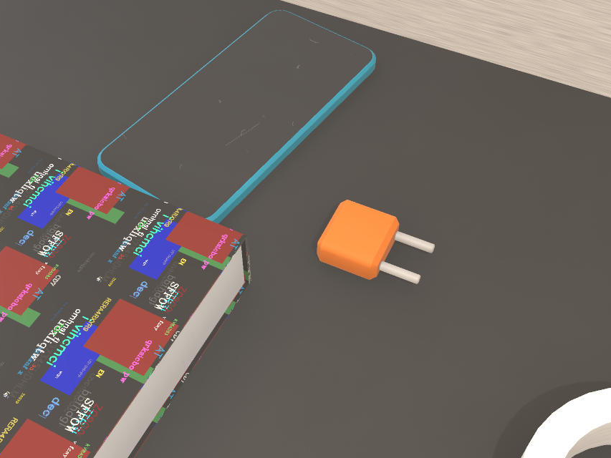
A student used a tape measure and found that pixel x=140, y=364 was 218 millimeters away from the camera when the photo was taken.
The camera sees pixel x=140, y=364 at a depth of 218 millimeters.
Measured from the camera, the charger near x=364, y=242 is 263 millimeters away.
